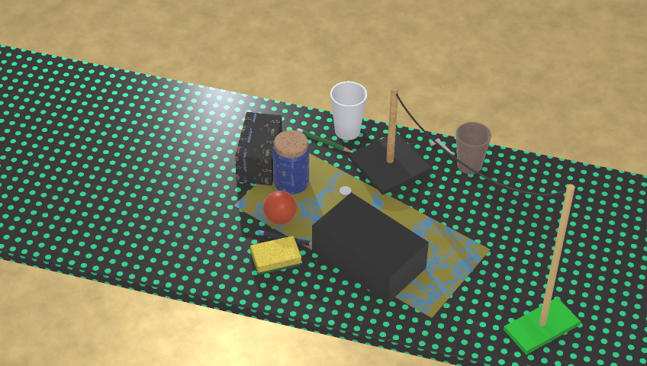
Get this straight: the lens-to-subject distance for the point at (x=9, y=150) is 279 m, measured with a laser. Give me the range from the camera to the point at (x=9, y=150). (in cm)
279 m can't be right. It looks like about 279 centimeters.
